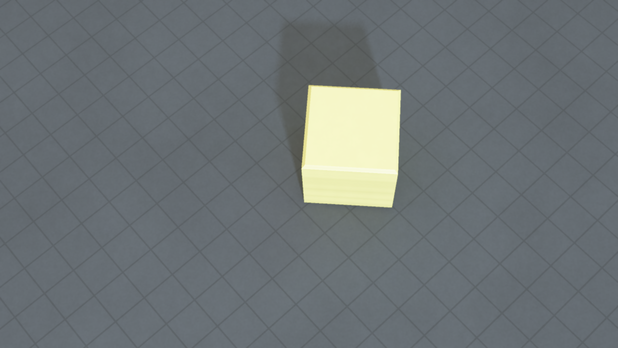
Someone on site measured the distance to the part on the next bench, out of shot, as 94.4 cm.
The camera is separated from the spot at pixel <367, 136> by 23.8 cm.
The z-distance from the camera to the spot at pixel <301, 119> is 27.1 cm.
